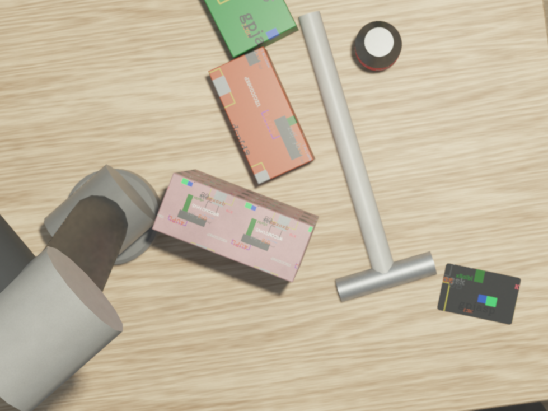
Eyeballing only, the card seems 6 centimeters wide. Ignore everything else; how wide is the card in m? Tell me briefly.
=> Around 0.05 m across.
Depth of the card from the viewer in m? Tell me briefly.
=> 1.73 m, roughly.
